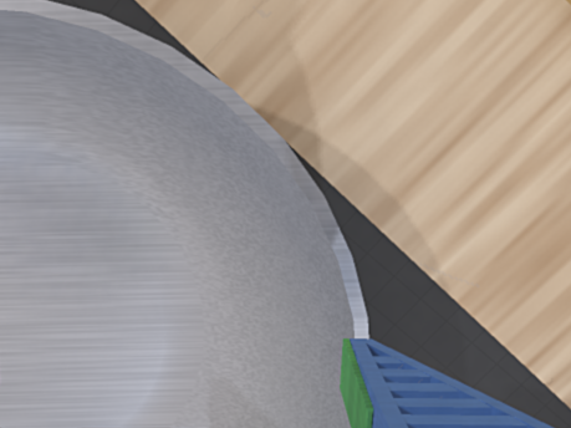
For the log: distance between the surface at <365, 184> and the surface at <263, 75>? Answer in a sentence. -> In the real scene, the surface at <365, 184> and the surface at <263, 75> are separated by 36 mm, point to point.
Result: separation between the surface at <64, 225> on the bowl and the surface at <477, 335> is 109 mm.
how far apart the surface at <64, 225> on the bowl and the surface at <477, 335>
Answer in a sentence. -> The segment joining the surface at <64, 225> on the bowl and the surface at <477, 335> has a length of 109 mm.
